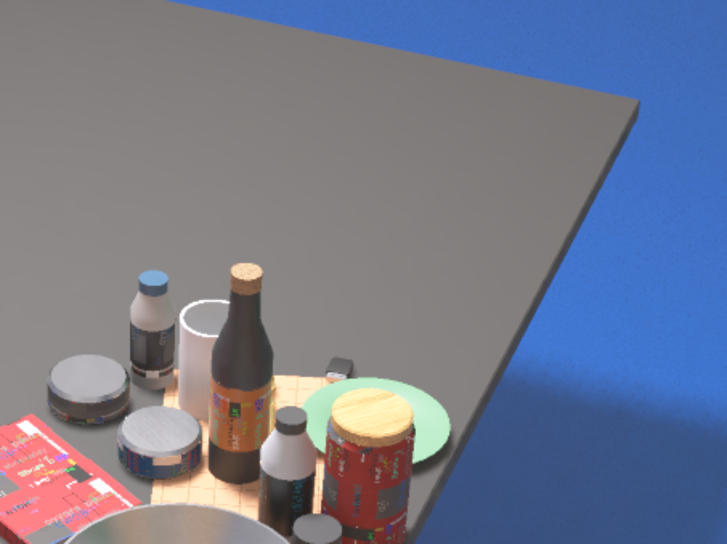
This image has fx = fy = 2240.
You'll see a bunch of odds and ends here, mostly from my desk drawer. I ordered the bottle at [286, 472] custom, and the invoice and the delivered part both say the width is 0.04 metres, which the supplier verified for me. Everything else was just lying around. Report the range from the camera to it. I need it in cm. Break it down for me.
Real span ~ 4.0 cm (given)
Edge pixels: (260, 473), (315, 477)
Apparent span = sqrt((315 - 260)**2 + (477 - 473)**2) = 55 px
Depth = focal length * real span / apparent span = 2240 * 4.0 / 55 = 162.9 cm
